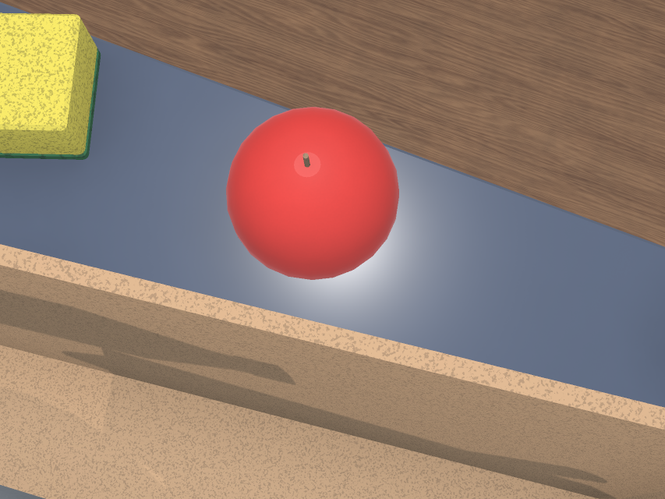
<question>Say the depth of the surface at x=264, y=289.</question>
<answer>493 millimeters</answer>
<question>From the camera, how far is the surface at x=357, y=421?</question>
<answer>406 millimeters</answer>
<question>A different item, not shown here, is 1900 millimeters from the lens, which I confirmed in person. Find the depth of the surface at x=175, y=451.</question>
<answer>469 millimeters</answer>
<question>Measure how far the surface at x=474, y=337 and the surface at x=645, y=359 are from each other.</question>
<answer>82 millimeters</answer>
